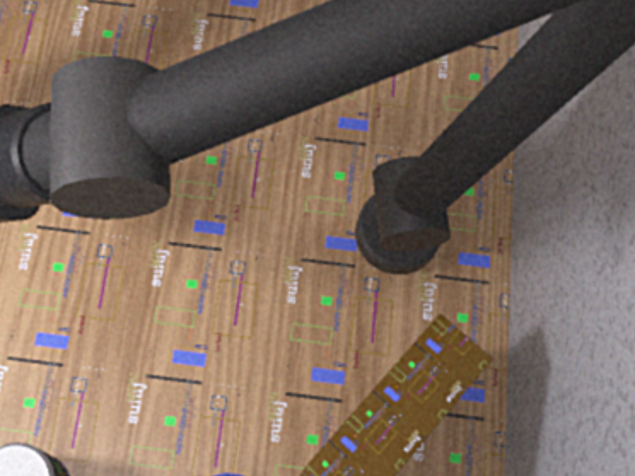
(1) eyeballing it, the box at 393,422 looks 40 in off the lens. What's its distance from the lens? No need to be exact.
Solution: ~33 in
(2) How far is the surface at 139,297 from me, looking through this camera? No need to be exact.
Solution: ~42 in
